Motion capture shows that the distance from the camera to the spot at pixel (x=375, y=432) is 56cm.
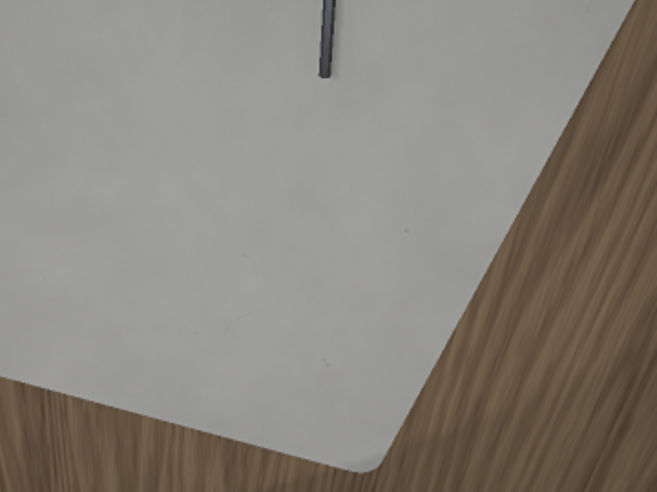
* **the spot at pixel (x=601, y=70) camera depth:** 40.6cm
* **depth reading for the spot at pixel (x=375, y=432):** 56cm
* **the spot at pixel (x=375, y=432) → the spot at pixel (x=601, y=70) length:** 33.7cm
